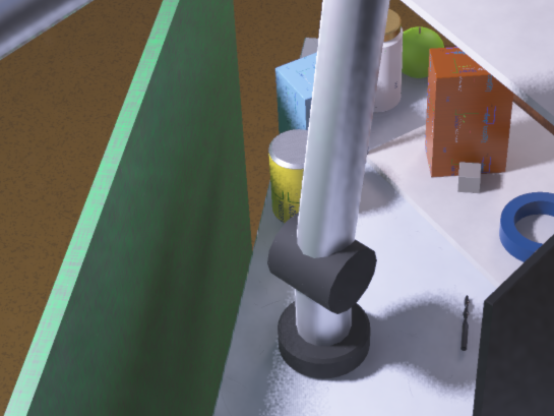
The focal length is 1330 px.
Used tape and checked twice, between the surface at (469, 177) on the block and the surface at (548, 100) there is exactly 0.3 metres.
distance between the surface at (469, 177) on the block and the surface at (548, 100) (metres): 0.3
